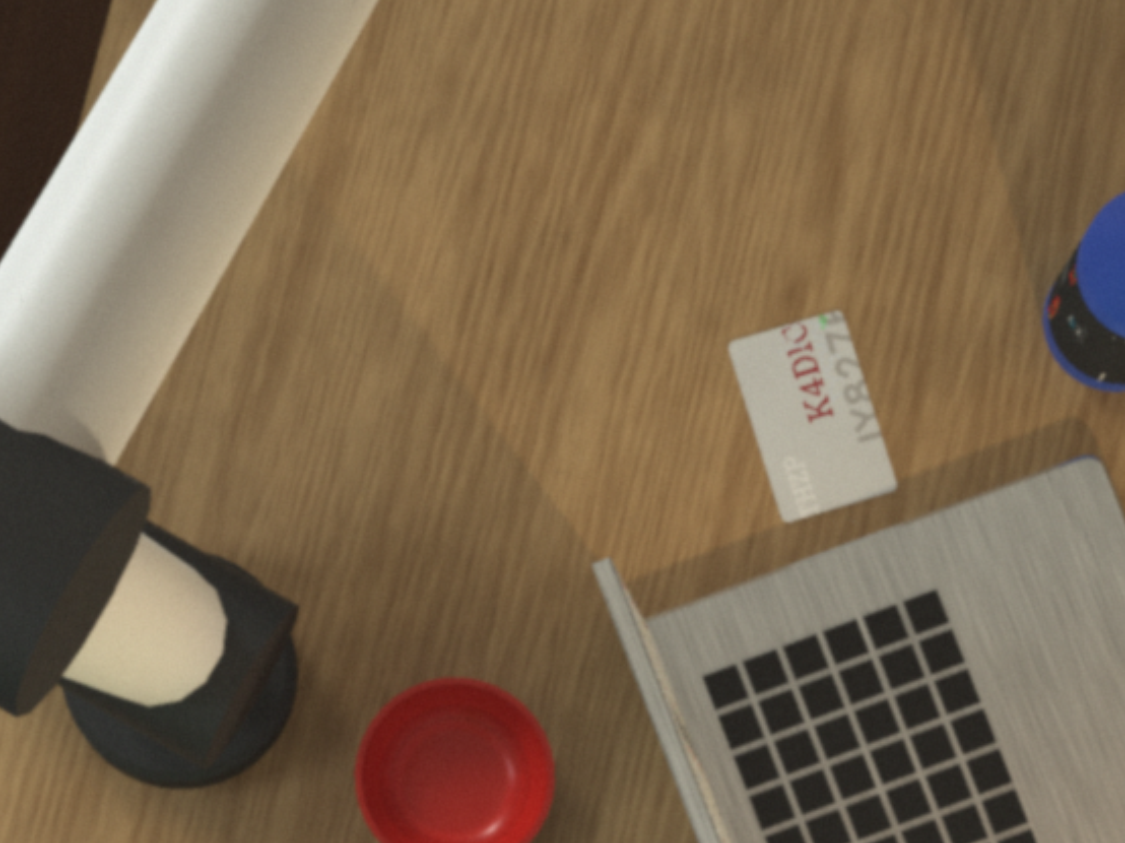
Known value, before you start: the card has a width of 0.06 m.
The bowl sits 1.93 m from the camera.
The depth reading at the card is 1.95 m.
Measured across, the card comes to 0.06 m.
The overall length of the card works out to 0.1 m.
